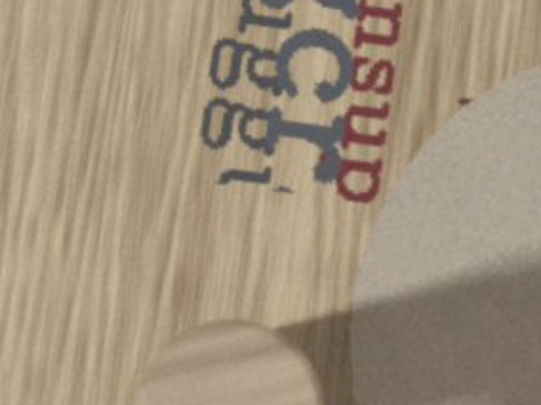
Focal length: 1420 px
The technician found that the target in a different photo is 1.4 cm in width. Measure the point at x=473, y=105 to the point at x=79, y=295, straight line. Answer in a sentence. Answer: They're about 6.6 cm apart.
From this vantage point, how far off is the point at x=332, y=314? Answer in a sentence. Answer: It's about 21.4 cm away.
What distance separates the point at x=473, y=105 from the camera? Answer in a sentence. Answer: I'd estimate 21.3 cm.
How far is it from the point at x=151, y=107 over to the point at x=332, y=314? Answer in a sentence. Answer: I'd say 4.2 cm.
